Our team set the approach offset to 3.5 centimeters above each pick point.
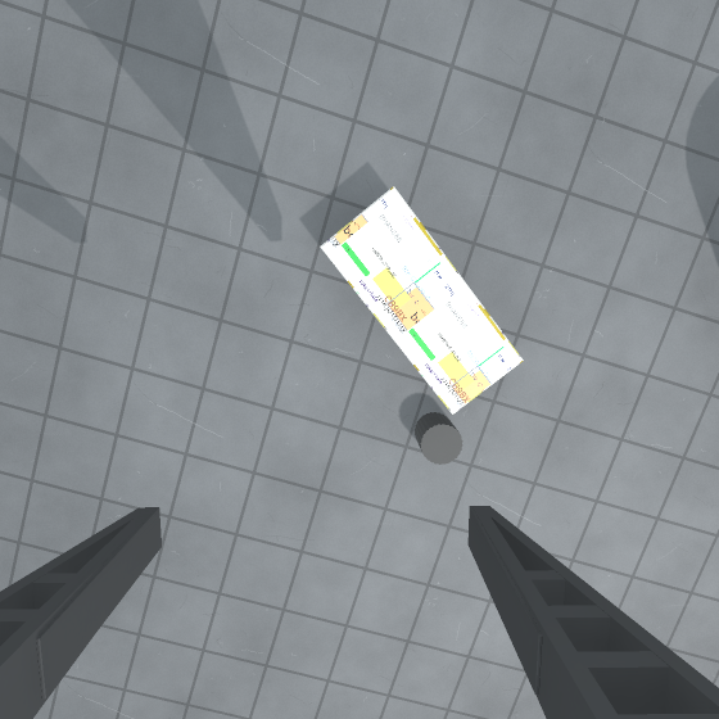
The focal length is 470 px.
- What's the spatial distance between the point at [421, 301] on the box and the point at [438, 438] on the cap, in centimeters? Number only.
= 7.1
